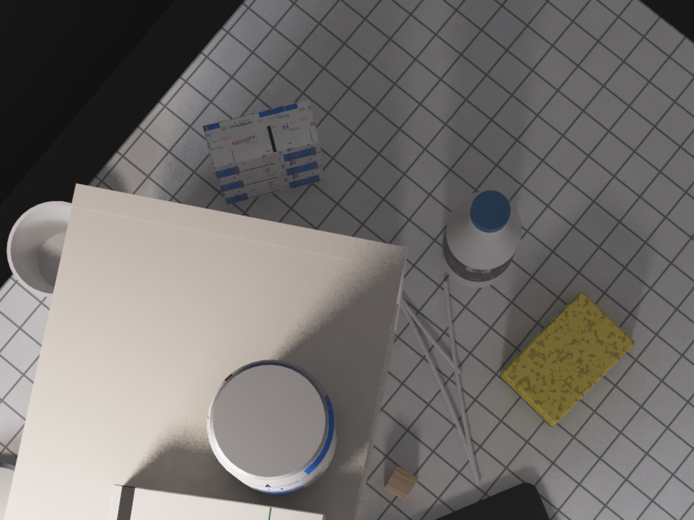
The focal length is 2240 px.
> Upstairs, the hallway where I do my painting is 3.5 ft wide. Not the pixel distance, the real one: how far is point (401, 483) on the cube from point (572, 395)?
Estimated: 0.5 ft.
